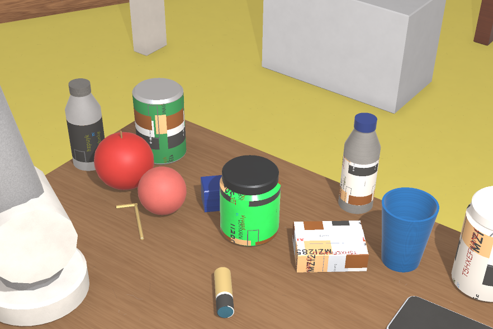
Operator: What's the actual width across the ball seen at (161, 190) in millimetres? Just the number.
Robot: 65
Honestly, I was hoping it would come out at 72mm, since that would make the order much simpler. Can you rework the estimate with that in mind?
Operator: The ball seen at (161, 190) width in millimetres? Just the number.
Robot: 65
